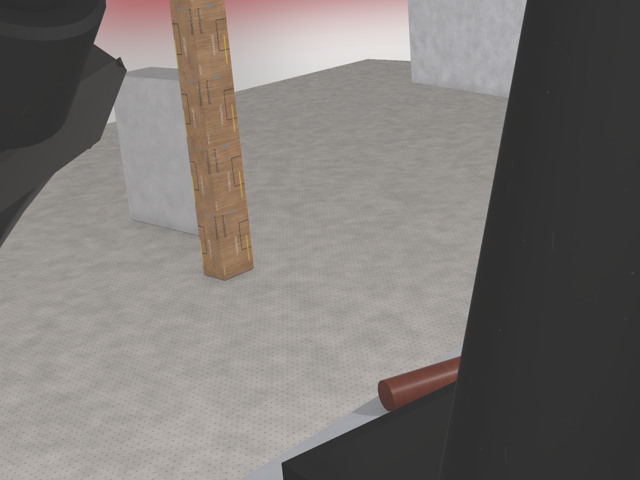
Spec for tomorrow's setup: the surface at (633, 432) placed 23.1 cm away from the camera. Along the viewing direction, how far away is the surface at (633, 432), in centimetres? 20.2 cm
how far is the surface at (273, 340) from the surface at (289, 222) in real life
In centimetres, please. 96 cm
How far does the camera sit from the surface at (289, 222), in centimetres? 332.2 cm
